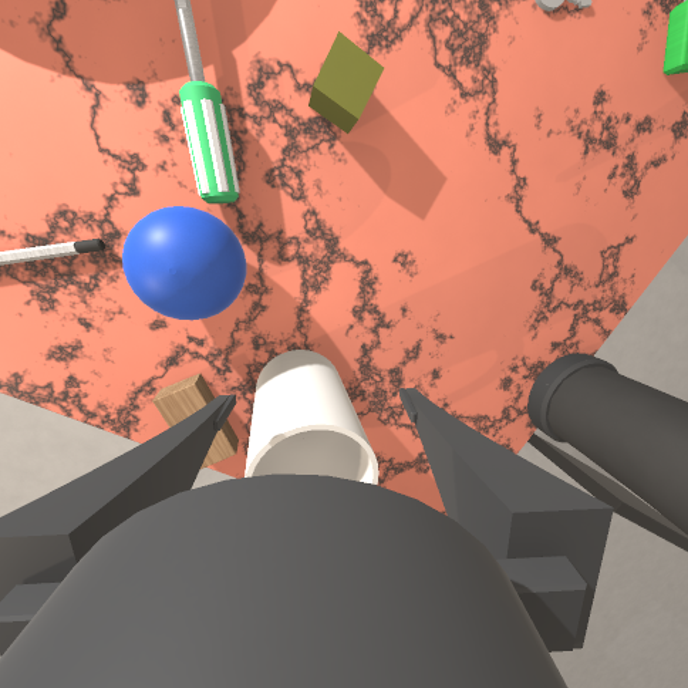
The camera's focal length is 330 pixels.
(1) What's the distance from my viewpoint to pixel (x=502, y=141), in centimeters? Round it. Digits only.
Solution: 24
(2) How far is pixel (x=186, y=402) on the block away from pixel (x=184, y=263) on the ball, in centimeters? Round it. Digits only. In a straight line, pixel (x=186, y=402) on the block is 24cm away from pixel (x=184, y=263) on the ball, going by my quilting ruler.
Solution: 24
